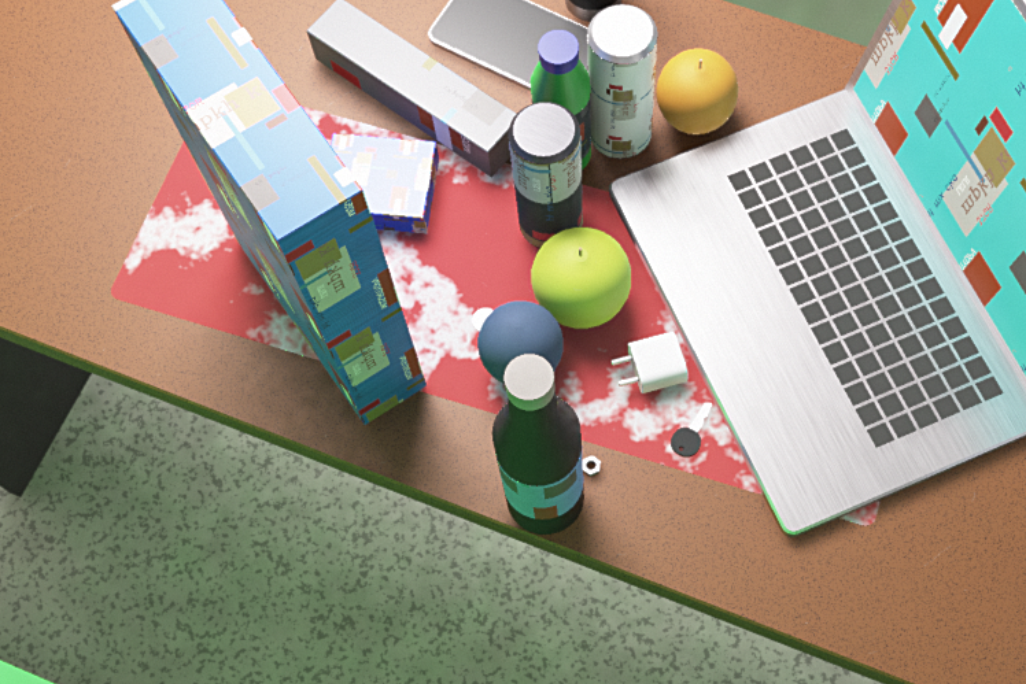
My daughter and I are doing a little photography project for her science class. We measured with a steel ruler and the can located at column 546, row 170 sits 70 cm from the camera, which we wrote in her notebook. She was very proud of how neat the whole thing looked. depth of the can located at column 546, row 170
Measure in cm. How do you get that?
Depth = 70.0 cm, as given
Answer: 70.0 cm
